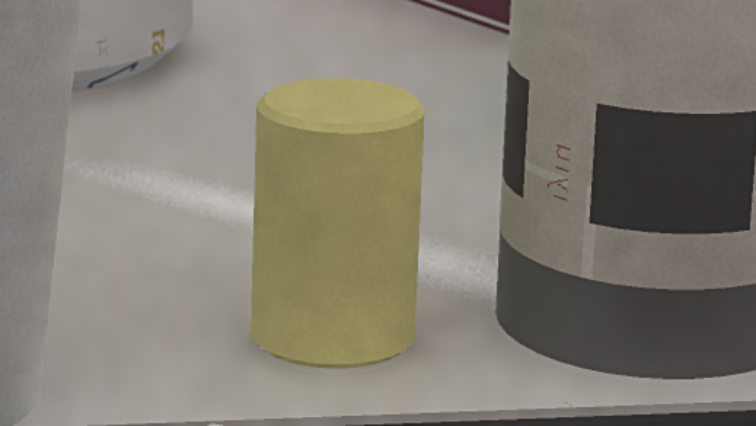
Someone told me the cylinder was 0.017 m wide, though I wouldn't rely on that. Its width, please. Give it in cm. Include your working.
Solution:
Depth ≈ 44.2 cm
Endpoints: (253, 219), (419, 226)
Size in the image = √((419 − 253)² + (226 − 219)²) = 166 px
Focal length ≈ 2860 px
Physical size = depth × size in the image ÷ focal length = 44.2 × 166 ÷ 2860 = 2.6 cm
